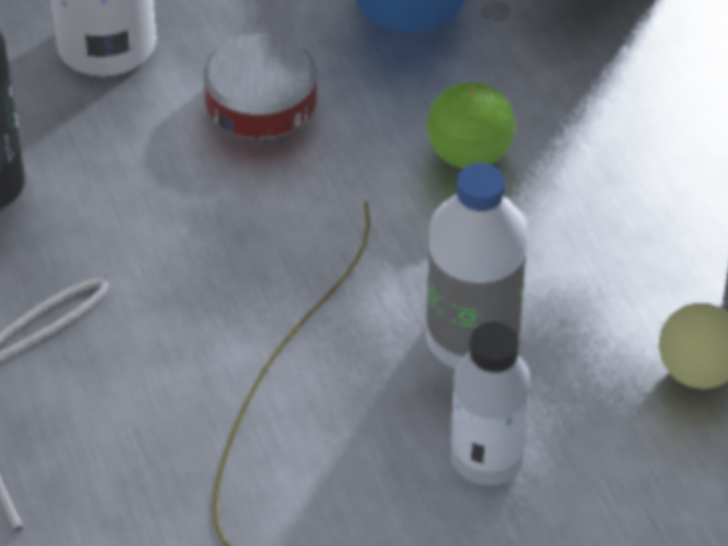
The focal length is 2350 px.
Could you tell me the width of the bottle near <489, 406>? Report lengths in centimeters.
5 centimetres
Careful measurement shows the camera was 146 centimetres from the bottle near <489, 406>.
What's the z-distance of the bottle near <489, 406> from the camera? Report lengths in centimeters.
146 centimetres
